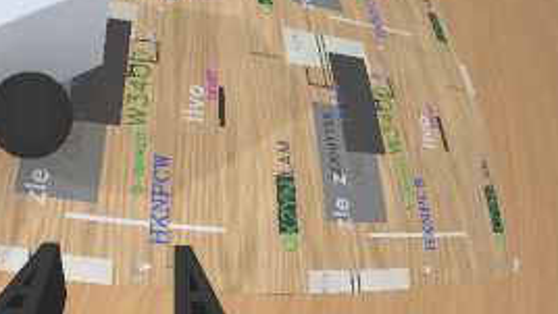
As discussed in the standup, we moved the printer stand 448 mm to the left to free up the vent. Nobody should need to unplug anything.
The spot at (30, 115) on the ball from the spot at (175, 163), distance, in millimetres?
83 mm

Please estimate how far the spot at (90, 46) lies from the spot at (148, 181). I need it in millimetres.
78 mm

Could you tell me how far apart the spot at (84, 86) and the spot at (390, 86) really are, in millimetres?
209 mm

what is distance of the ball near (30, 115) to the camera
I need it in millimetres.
175 mm

